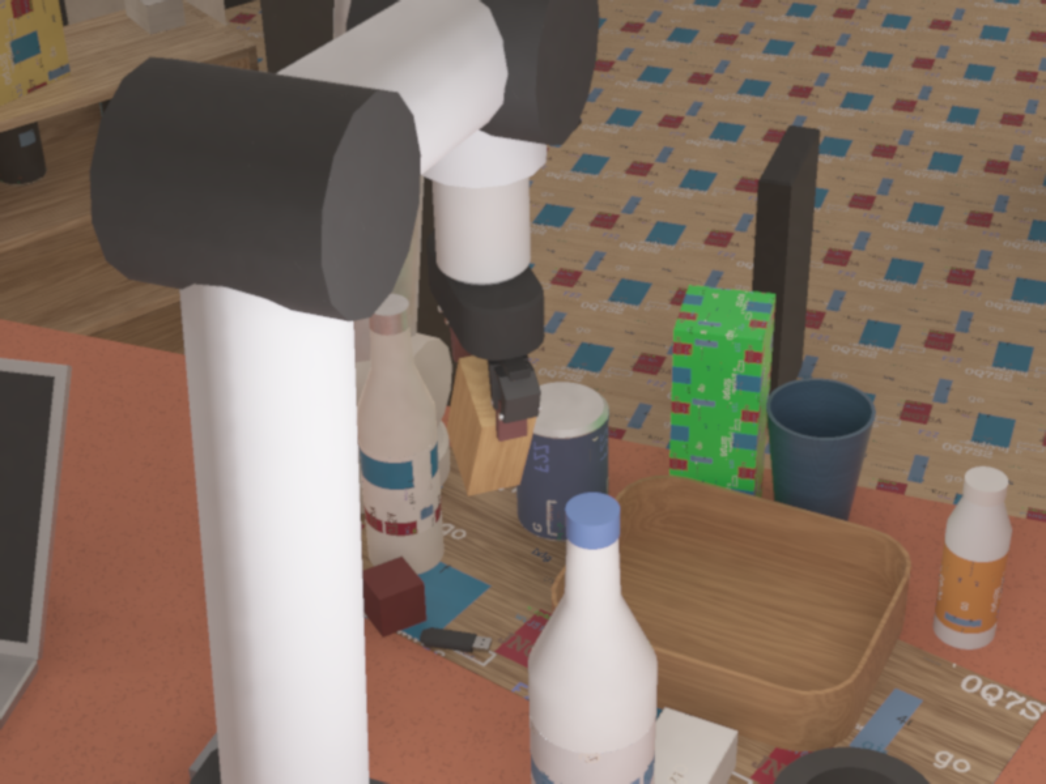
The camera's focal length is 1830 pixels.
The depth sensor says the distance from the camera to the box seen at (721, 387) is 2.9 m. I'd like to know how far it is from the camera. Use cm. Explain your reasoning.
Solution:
Distance = 290.0 cm (from the question)
Answer: 290.0 cm
